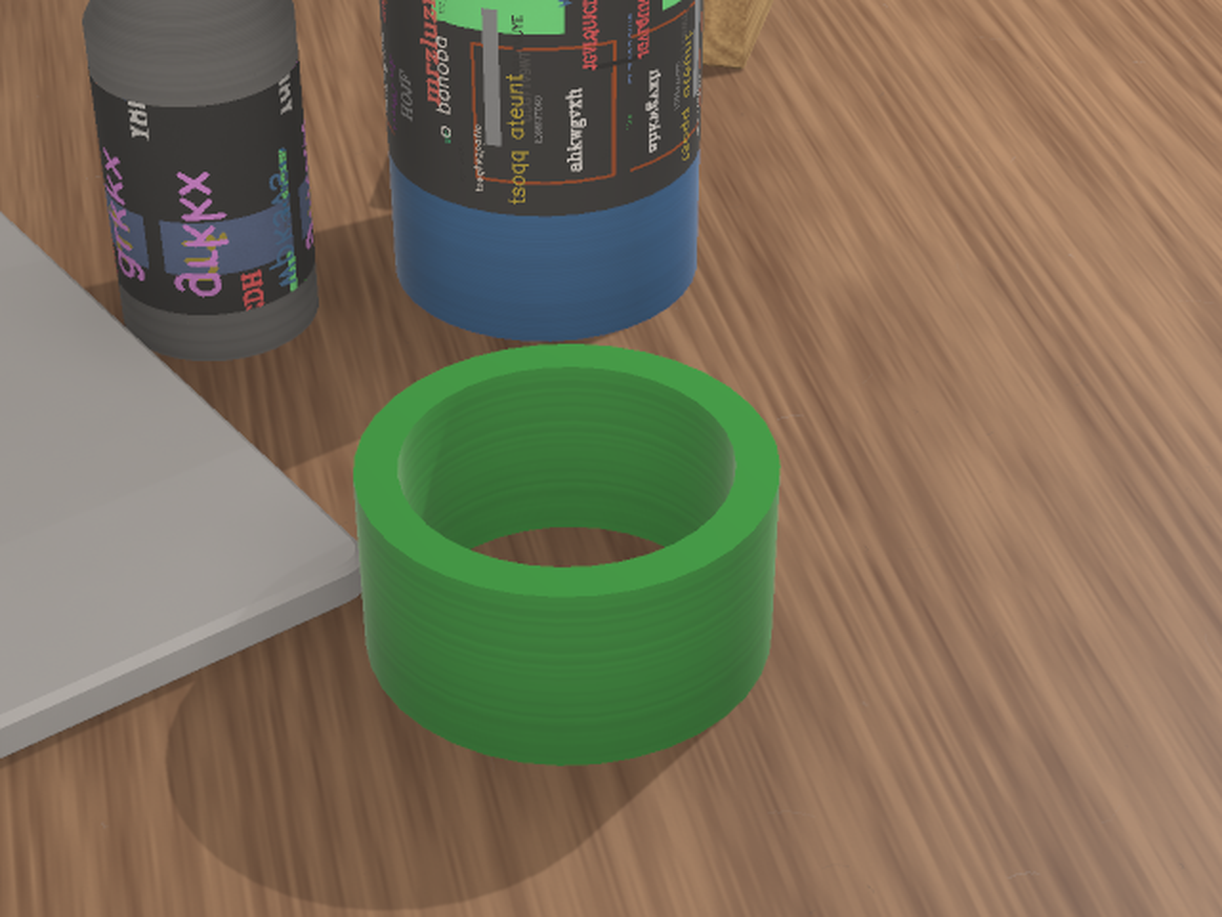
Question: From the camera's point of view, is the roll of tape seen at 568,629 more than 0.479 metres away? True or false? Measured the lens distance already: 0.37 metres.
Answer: false

